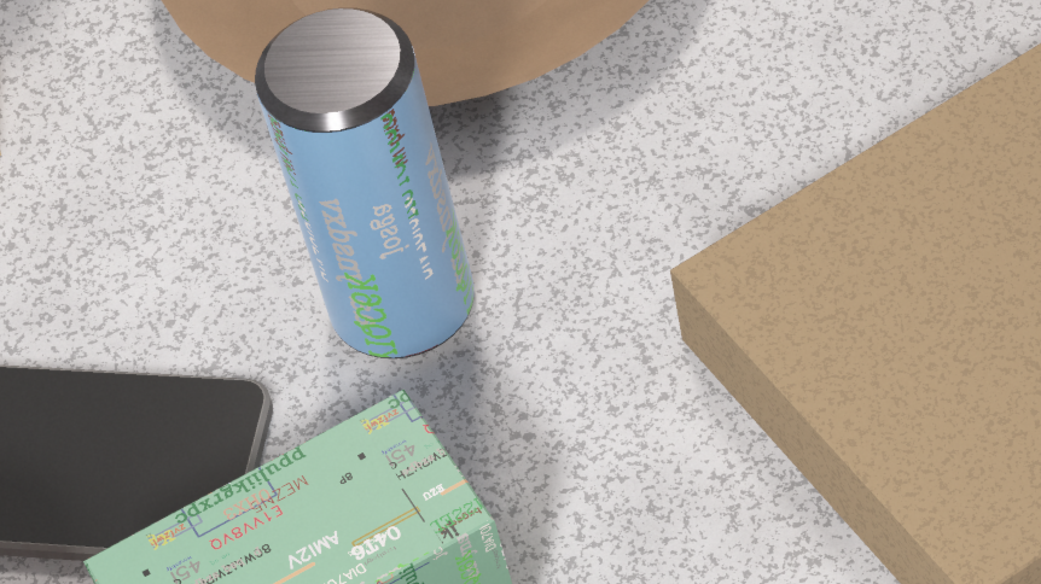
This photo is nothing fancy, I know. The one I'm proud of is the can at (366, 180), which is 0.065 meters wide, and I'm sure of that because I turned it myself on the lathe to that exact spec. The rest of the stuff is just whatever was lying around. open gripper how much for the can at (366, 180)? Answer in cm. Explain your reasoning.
Real size = 6.5 cm (your figure)
So the width is 6.5 cm.
